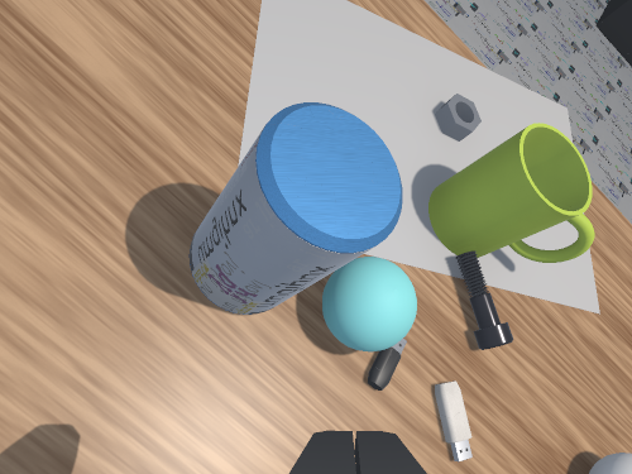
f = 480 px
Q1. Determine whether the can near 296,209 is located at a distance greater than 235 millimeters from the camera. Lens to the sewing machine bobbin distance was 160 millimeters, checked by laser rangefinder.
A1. No

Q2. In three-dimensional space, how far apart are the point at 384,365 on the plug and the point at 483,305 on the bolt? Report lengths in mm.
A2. Estimated: 95 millimeters.

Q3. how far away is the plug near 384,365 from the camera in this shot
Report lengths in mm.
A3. I'd say 300 millimeters.

